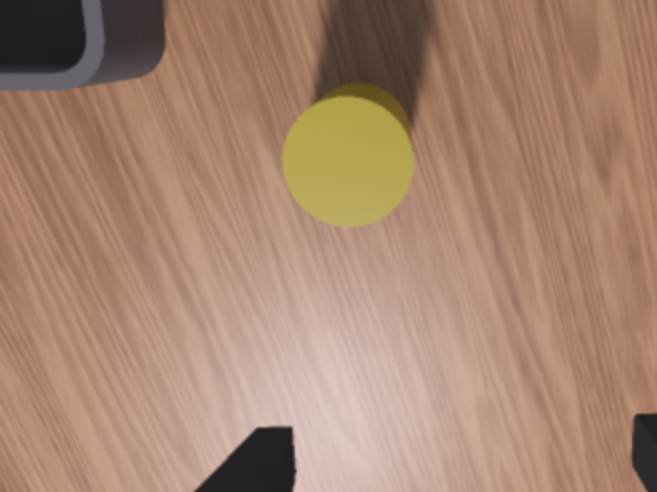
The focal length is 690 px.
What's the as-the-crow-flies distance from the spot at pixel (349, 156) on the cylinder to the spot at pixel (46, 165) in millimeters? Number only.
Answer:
154
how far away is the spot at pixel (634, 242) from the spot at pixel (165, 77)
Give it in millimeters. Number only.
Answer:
216
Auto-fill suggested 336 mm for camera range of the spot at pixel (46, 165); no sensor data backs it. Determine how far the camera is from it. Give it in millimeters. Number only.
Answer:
314
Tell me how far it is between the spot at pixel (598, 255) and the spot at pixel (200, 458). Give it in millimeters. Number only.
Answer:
217
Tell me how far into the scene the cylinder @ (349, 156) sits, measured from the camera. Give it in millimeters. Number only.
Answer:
231
